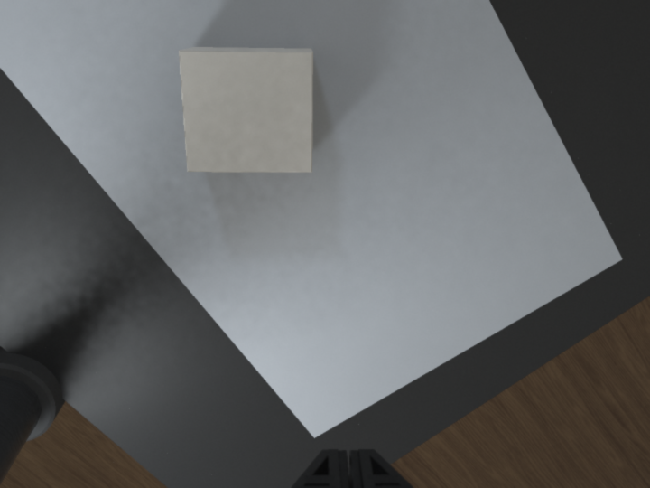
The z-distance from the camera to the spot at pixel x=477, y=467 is 172 centimetres.
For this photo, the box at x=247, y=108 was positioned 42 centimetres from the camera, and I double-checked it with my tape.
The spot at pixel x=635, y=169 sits 52 centimetres from the camera.
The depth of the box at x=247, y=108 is 42 centimetres.
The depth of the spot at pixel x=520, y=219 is 53 centimetres.
